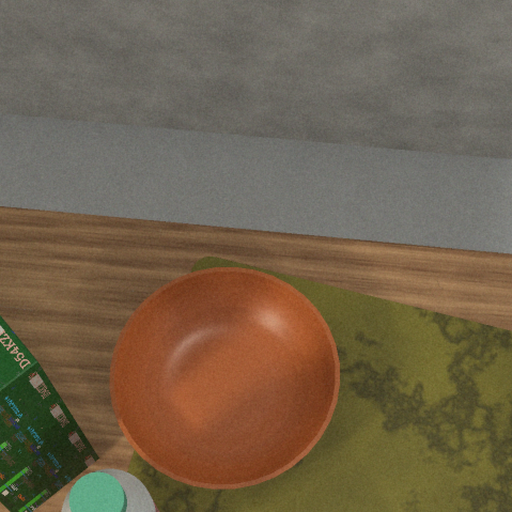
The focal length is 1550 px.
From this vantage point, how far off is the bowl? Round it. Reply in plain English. The camera is 39in from the bowl.
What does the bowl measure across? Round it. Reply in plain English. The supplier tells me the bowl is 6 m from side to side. That 6 m doesn't fit this picture. I'd estimate 6in.
